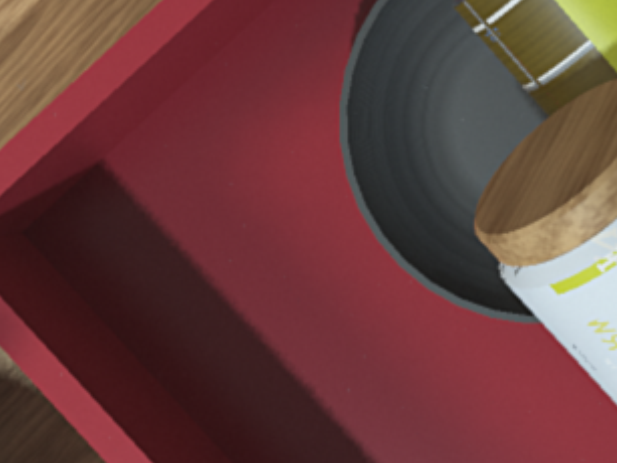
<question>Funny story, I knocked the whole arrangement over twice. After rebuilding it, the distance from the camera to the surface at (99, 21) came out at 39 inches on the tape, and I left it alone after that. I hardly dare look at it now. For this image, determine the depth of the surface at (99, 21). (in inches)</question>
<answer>39 inches</answer>
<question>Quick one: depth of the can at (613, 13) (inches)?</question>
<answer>Approx. 32.3 inches</answer>
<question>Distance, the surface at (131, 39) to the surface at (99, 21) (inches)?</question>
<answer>Approx. 6.9 inches</answer>
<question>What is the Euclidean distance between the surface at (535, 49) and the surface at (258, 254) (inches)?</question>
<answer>Approx. 9 inches</answer>
